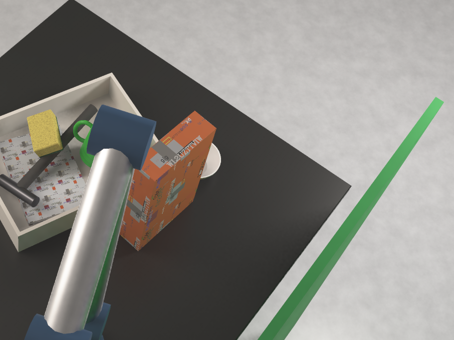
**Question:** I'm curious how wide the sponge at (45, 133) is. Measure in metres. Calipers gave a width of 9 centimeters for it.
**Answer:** 0.09 m.

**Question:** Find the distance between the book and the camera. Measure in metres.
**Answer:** 2.74 m.

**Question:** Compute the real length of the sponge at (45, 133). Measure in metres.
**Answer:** 0.13 m.

